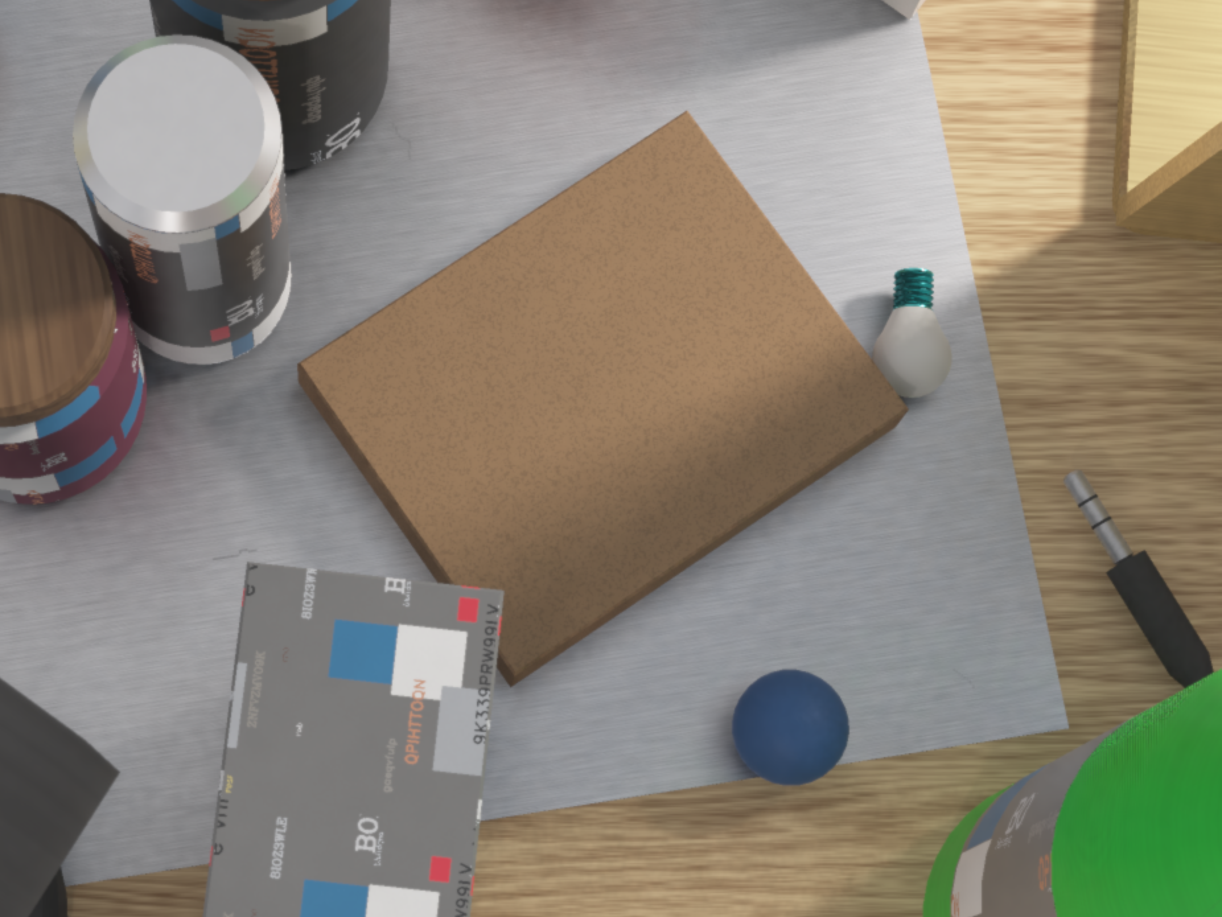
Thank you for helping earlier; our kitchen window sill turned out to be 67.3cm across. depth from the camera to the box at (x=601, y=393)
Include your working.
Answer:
Physical size ≈ 14.1 cm
Edge pixels: (400, 528), (797, 259)
Size in the image = √((797 - 400)² + (528 - 259)²) = 480 px
Focal length ≈ 2890 px
Depth = focal length · physical size / size in the image = 2890 · 14.1 / 480 = 84.9 cm
